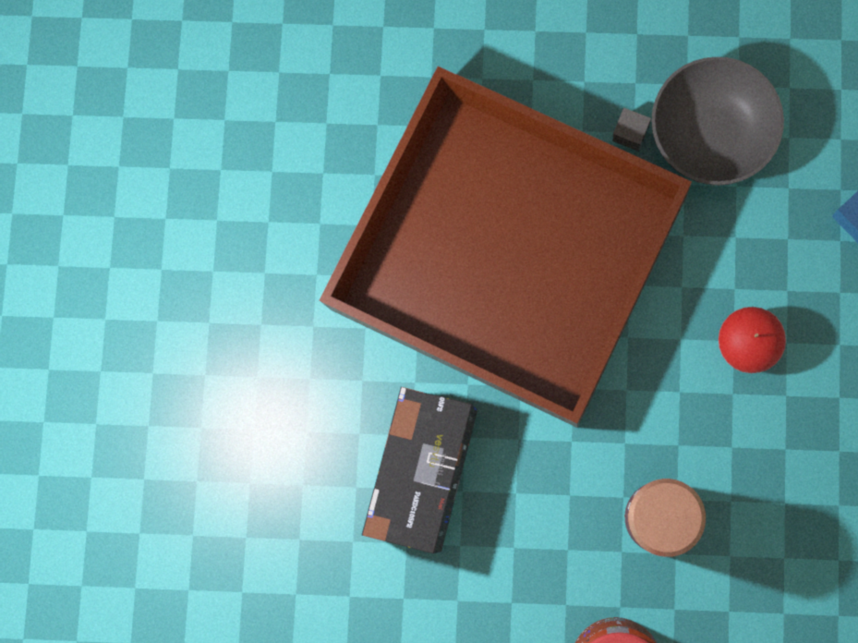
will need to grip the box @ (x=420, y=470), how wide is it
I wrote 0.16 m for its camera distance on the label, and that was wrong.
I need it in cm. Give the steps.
Distance from the camera ~ 127.7 cm
Edges: (382, 461), (459, 480)
Size in the image = sqrt((459 - 382)**2 + (480 - 461)**2) = 79 px
Focal length ~ 1430 px
True size = distance from the camera * size in the image / focal length = 127.7 * 79 / 1430 = 7.1 cm
